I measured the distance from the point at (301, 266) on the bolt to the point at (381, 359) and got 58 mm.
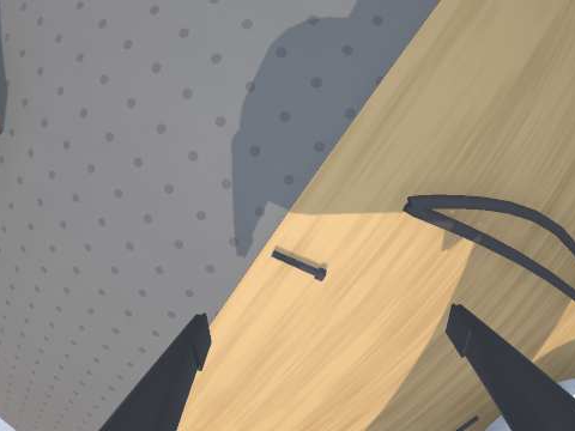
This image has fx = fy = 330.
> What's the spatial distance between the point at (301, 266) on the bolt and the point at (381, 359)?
I get 58 mm.
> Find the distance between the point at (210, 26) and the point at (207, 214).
59 mm
